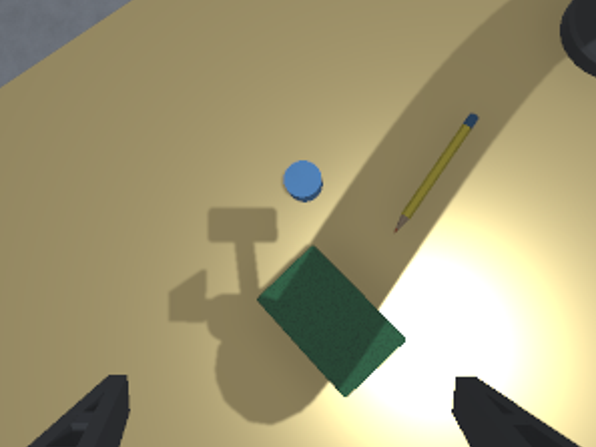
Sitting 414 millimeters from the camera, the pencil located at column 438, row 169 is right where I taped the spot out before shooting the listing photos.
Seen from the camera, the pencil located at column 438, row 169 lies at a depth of 414 millimeters.
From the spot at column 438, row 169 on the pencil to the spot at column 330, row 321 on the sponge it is 152 millimeters.
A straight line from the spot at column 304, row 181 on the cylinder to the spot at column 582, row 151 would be 220 millimeters long.
